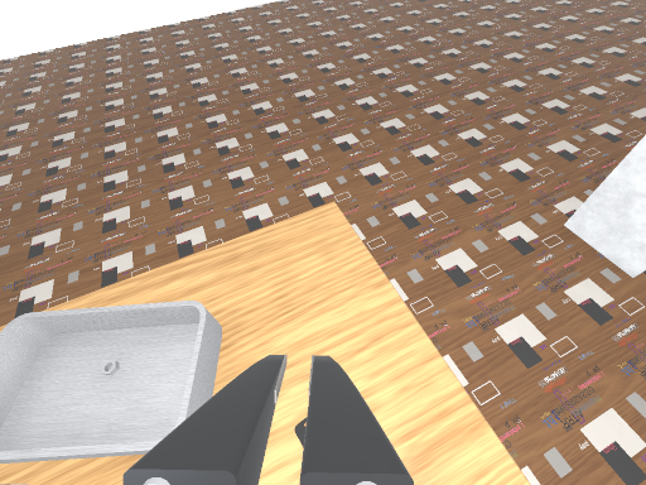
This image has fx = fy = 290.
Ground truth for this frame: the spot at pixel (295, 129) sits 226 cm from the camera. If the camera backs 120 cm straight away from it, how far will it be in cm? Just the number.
346

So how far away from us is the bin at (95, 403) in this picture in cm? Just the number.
42

